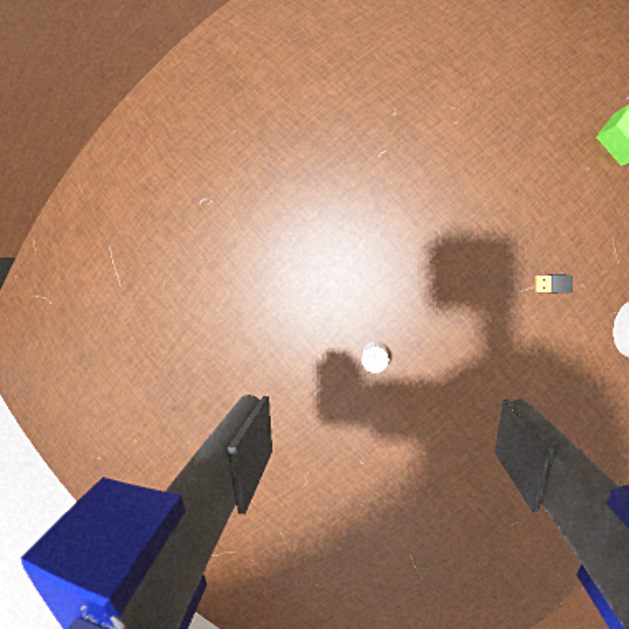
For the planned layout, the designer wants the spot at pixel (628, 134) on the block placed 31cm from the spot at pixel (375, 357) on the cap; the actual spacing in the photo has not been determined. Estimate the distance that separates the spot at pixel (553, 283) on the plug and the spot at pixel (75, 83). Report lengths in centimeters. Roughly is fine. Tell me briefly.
Straight line: 202cm.
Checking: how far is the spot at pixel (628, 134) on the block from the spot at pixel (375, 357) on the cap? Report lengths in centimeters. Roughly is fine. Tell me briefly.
roughly 26cm
